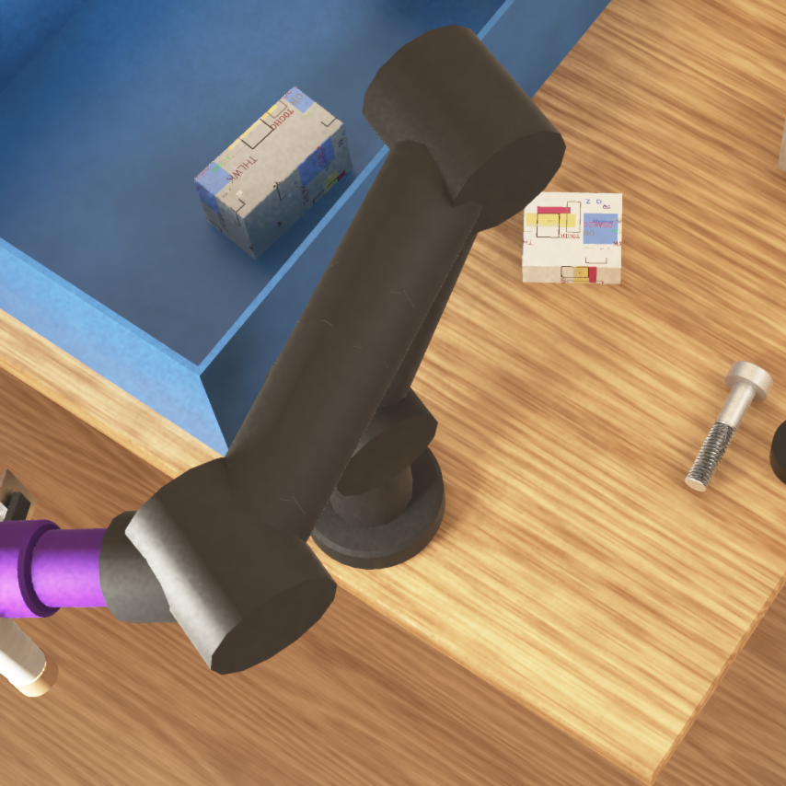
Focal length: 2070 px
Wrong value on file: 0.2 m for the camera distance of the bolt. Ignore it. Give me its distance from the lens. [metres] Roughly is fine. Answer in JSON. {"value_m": 1.7}
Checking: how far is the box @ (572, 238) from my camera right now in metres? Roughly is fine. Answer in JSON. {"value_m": 1.8}
